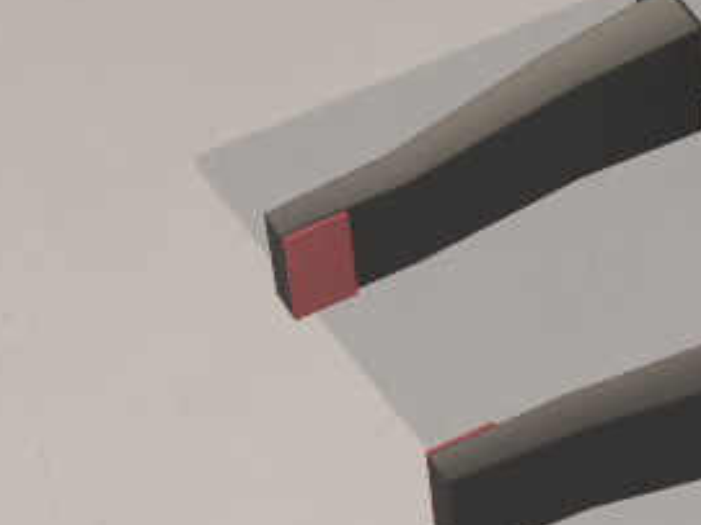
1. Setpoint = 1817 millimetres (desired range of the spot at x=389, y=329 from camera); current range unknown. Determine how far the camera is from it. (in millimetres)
Approximately 1877 millimetres
